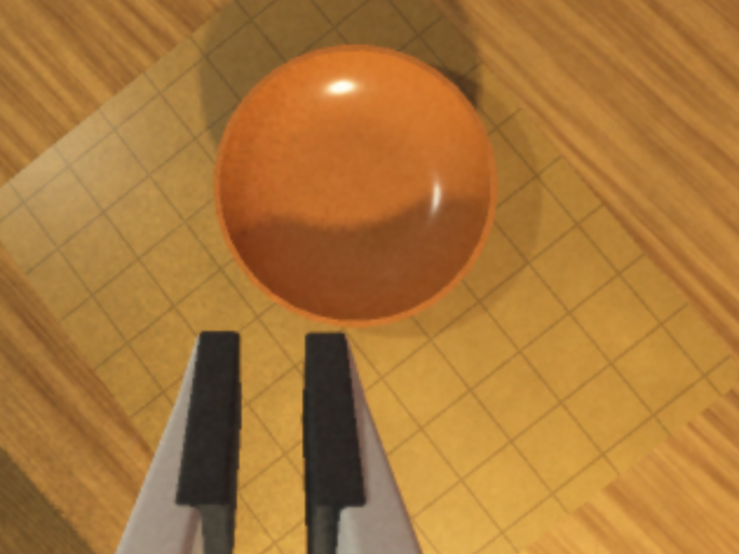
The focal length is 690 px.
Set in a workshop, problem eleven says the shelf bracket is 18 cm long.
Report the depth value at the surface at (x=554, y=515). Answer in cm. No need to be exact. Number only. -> 37
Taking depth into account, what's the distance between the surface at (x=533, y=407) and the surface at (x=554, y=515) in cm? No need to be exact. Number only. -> 5
